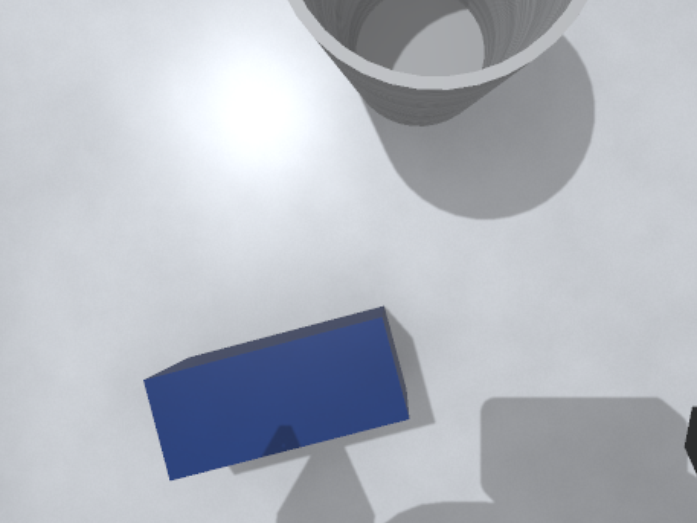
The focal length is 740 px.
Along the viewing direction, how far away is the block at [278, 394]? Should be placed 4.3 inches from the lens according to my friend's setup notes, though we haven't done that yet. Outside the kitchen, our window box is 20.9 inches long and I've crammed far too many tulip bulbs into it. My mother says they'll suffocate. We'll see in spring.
Approximately 9 inches

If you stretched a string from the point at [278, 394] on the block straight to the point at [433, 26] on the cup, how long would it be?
Approximately 5.7 inches

